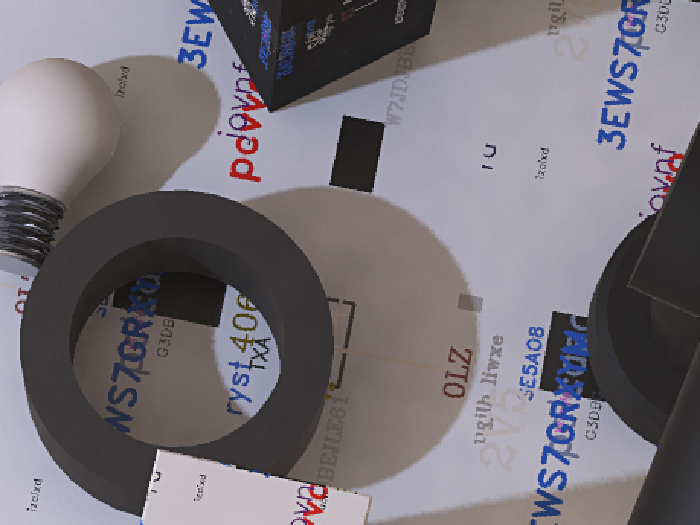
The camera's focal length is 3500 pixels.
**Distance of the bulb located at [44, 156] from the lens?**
The depth is 125 cm.

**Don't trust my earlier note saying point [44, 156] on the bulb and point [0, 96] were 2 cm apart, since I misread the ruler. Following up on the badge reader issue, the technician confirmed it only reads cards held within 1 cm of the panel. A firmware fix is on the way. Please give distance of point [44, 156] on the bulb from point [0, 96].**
I get 3 cm.

